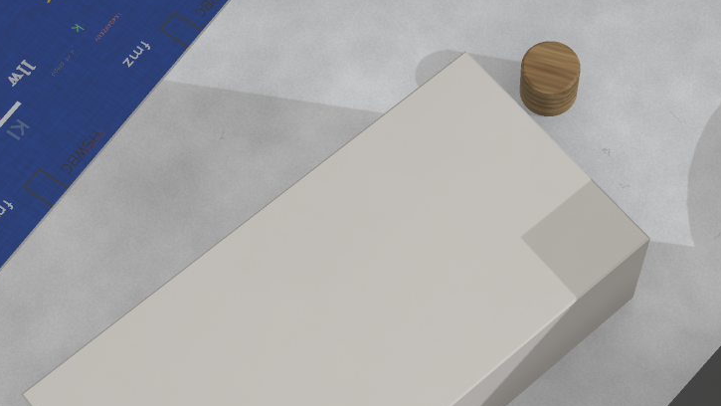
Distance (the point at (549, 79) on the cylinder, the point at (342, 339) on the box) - 15.5 cm
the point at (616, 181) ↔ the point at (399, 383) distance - 15.2 cm
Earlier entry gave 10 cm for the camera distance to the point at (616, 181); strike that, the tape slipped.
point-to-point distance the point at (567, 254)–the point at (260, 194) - 15 cm
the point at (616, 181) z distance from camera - 63.6 cm
